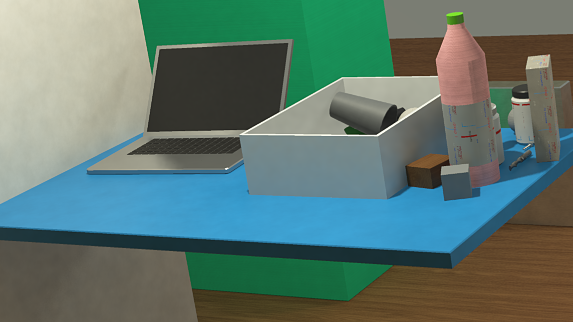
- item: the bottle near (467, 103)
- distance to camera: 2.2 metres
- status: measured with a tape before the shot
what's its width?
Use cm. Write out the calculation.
Depth = 220.0 cm (from the question)
Edge pixels: (441, 103), (489, 96)
Size in pixels = sqrt((489 - 441)**2 + (103 - 96)**2) = 49 px
Focal length ~ 1520 px
Actual size = depth * size in pixels / focal length = 220.0 * 49 / 1520 = 7.1 cm
